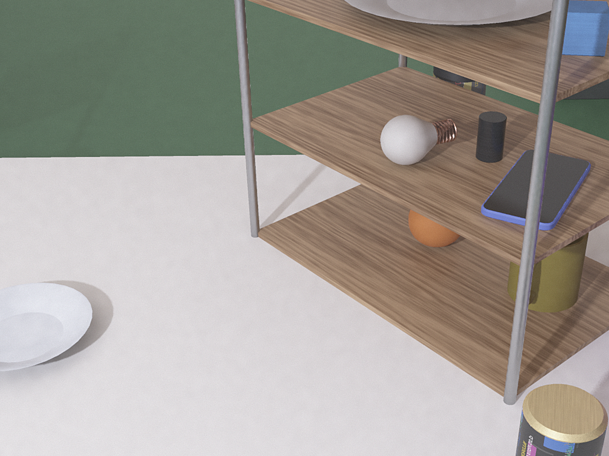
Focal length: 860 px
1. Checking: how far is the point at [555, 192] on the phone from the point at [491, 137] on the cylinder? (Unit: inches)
4 inches.
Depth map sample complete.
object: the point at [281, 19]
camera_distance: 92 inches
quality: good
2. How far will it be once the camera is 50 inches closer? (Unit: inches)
42 inches.
